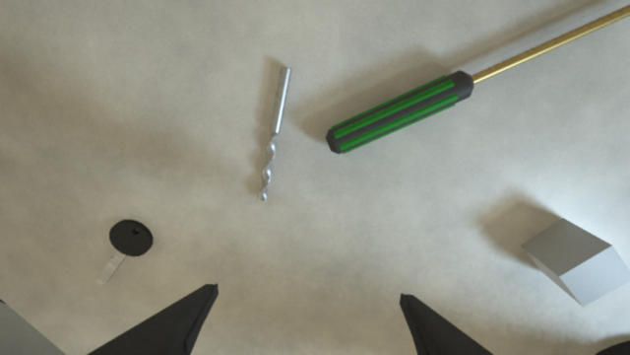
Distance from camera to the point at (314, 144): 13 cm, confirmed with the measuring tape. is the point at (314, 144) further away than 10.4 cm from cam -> Yes.
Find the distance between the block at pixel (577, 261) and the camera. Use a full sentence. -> The block at pixel (577, 261) has a depth from the camera of 12.4 cm.
